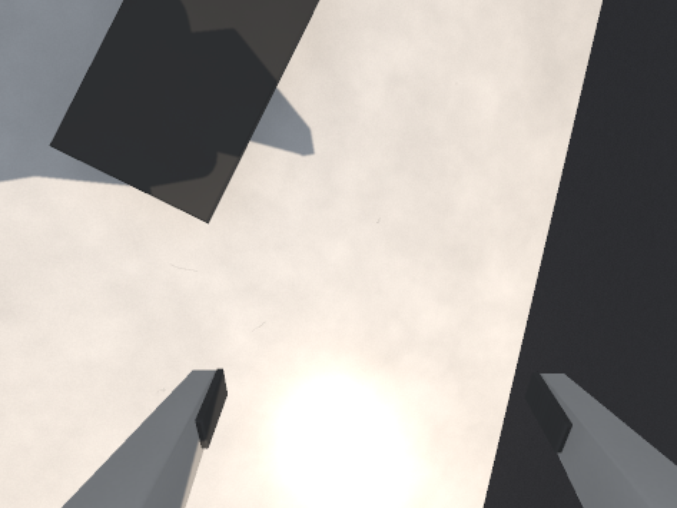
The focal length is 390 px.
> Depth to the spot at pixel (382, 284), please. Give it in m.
0.24
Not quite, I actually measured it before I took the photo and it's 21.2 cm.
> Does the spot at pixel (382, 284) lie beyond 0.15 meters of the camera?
yep
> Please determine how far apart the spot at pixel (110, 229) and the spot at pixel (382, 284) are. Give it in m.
0.133
